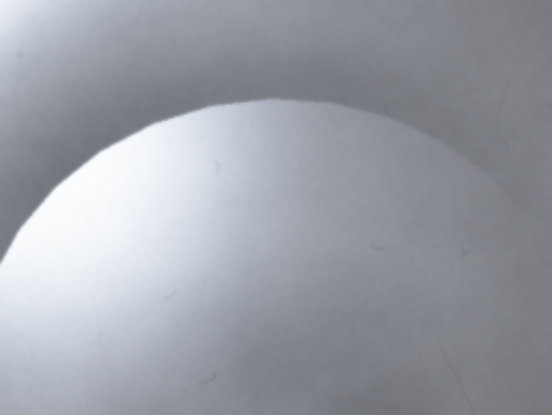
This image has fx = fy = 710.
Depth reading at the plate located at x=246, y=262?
14.9 centimeters
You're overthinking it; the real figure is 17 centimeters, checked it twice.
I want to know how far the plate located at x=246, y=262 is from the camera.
17 centimeters
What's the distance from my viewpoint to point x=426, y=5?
15.6 centimeters
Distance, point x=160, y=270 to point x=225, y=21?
5.8 centimeters
